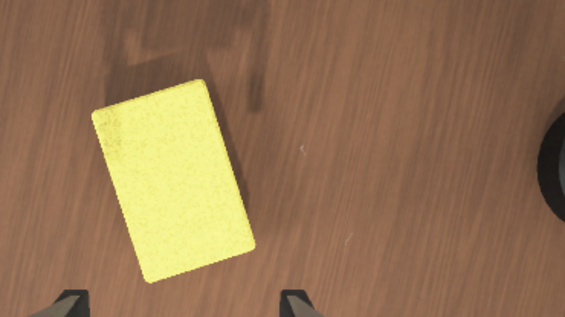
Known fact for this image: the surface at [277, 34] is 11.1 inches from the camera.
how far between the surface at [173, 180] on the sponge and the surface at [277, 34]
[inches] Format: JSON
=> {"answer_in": 4.7}
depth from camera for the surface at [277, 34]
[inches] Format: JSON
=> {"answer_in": 11.1}
